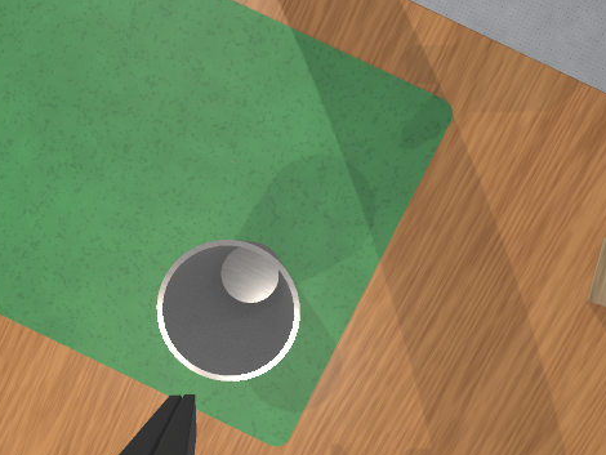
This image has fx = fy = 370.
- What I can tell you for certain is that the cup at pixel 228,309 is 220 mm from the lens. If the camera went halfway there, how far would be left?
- 110 mm
